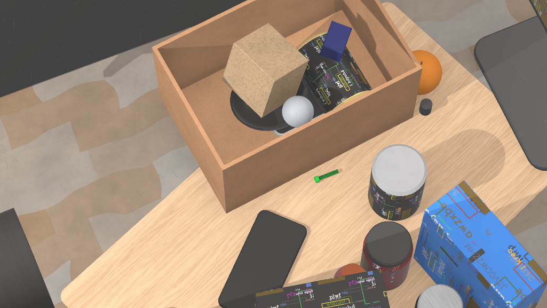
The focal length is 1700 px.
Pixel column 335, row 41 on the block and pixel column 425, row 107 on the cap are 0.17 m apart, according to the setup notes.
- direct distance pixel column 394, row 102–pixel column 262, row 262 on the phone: 0.29 m
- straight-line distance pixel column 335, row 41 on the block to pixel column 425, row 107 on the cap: 0.17 m
